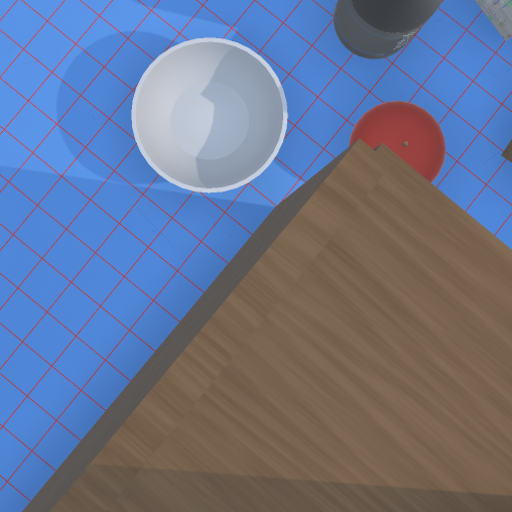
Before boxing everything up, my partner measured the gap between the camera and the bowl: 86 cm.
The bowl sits 86 cm from the camera.
